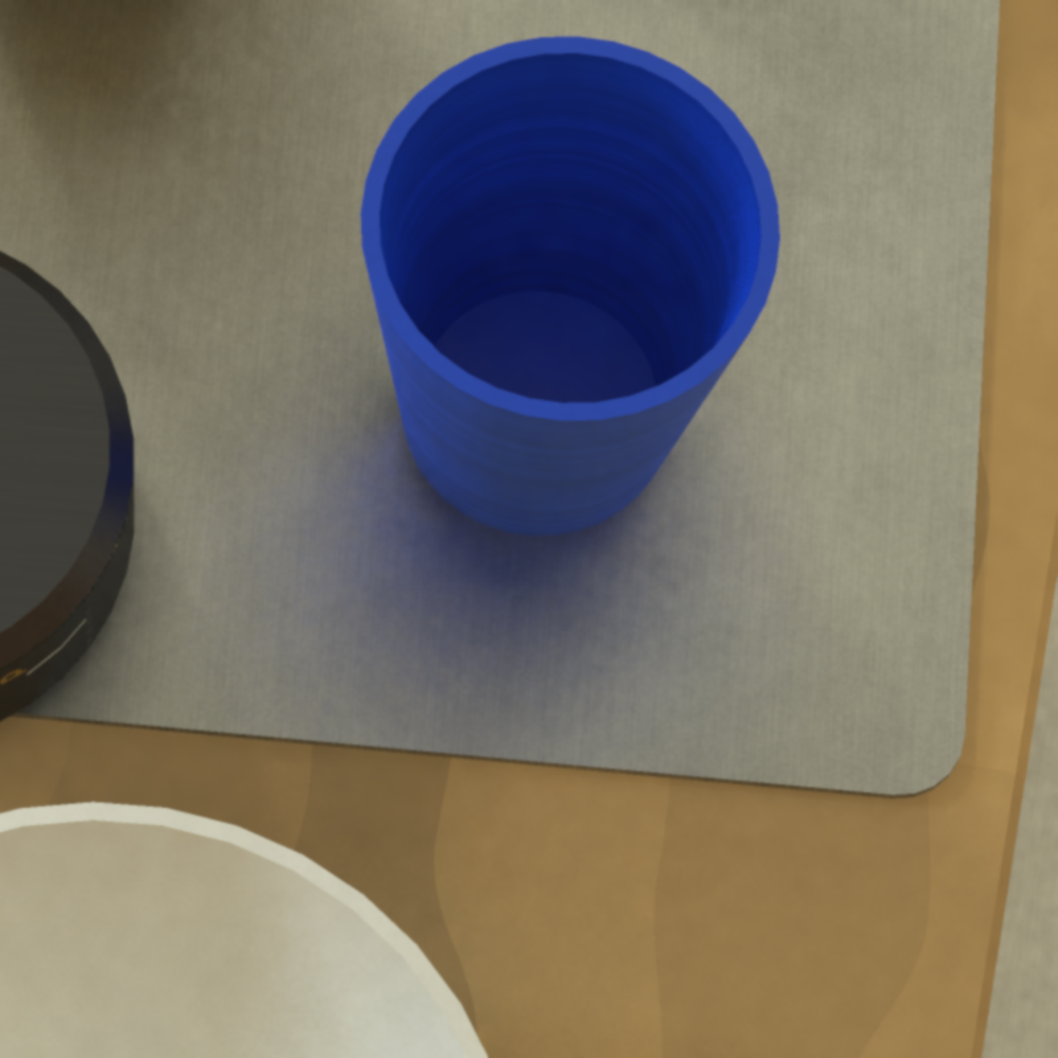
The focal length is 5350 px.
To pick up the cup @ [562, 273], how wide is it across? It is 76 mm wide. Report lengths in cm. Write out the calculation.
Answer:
Physical size: about 7.6 cm (given)
Answer: 7.6 cm
